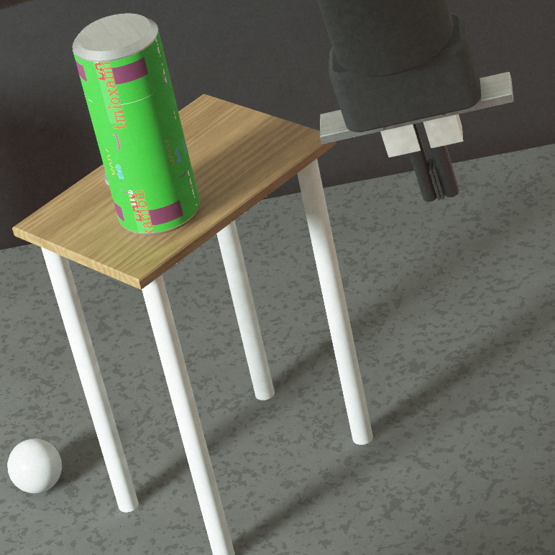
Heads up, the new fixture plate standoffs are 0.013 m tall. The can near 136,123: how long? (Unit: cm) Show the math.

Distance from the camera ≈ 126.3 cm
Edges: (109, 15), (164, 233)
Size in the image = √((164 − 109)² + (233 − 15)²) = 225 px
Focal length ≈ 2050 px
True size = distance from the camera × size in the image / focal length = 126.3 × 225 / 2050 = 13.9 cm
